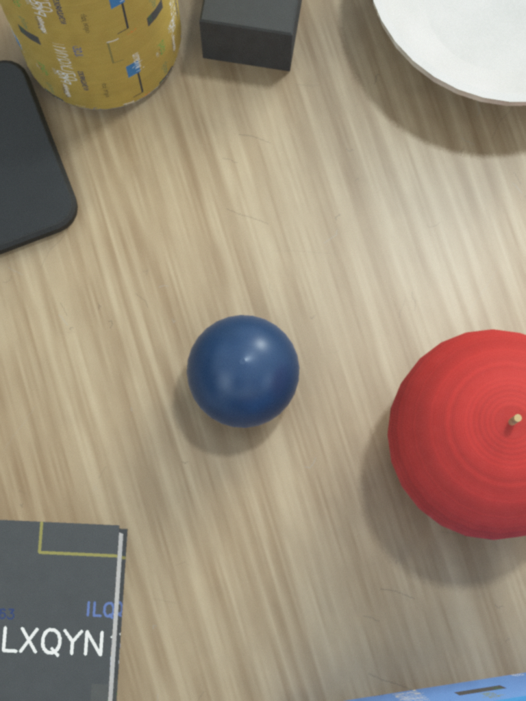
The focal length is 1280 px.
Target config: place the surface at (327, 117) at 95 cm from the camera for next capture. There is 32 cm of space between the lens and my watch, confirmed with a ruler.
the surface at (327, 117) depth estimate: 53 cm
